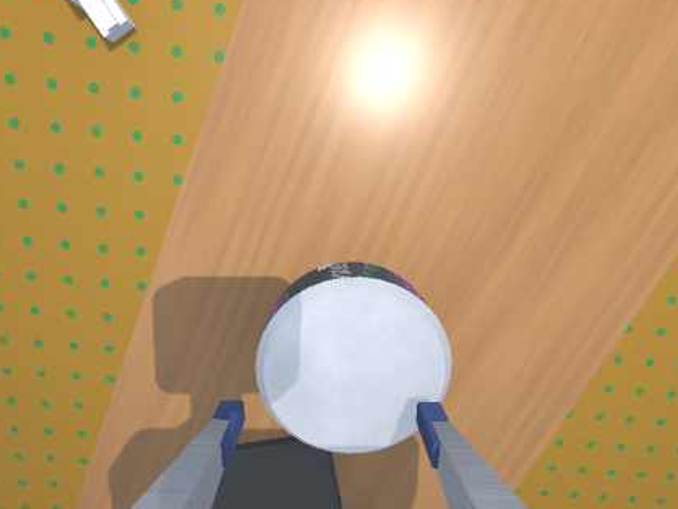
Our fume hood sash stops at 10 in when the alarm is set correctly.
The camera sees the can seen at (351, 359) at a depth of 5.8 in.
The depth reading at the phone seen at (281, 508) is 7.7 in.
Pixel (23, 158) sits 6.2 in from the camera.
